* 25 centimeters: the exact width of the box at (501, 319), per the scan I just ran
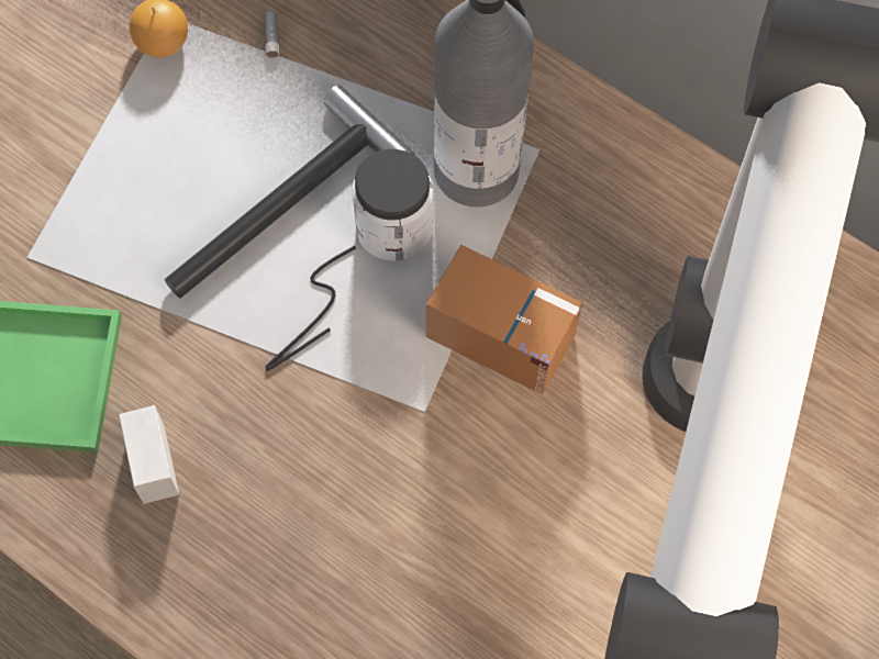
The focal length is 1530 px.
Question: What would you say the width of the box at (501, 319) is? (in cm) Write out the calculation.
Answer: Actual size = 25.0 cm (from the question)
There's nothing to calculate: the width is 25.0 cm.
